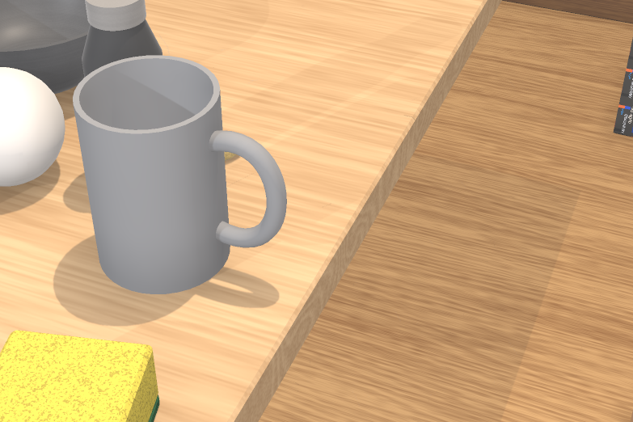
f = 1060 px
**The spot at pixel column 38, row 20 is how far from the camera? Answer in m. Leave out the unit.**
0.728

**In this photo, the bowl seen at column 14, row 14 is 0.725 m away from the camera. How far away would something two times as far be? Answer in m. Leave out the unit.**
1.45

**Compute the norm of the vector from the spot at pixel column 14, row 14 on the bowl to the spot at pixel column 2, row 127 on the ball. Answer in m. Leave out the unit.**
0.194

